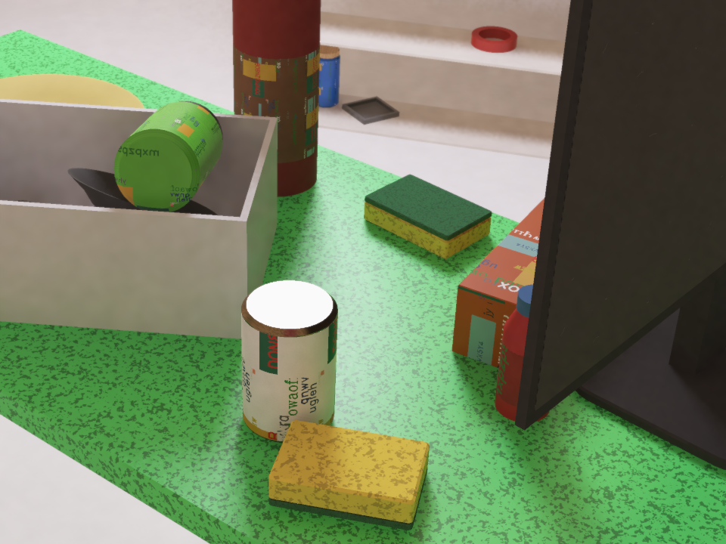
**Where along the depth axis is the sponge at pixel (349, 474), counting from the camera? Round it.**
94 centimeters.

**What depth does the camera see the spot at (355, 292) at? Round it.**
120 centimeters.

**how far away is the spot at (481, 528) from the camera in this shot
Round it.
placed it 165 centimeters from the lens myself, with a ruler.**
165 centimeters.

